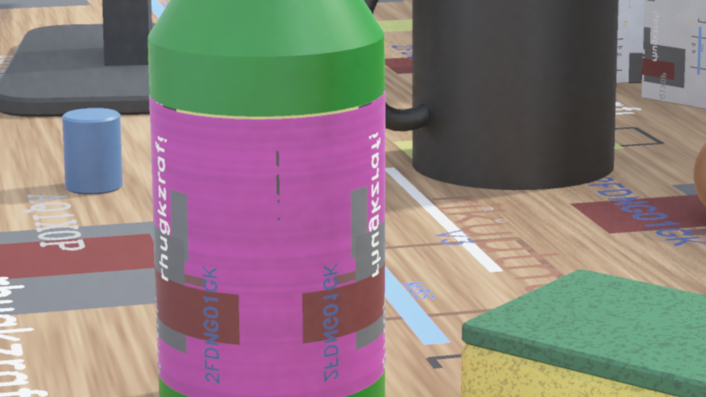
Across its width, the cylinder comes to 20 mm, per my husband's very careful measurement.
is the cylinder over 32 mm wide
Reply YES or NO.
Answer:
NO
